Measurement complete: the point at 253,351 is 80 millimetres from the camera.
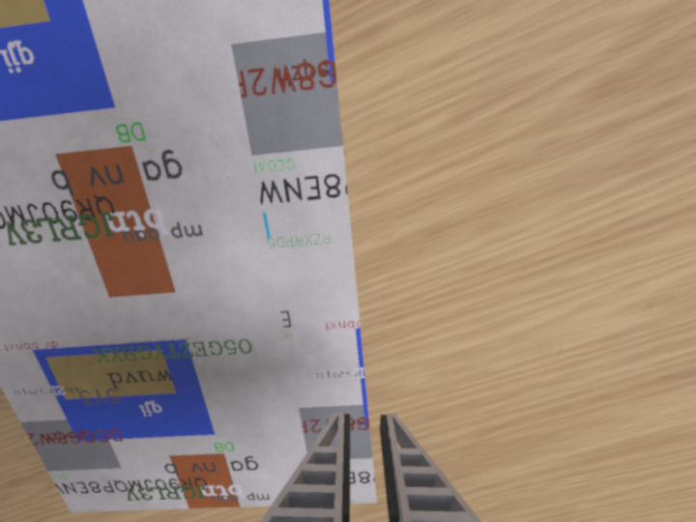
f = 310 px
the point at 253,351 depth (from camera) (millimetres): 80
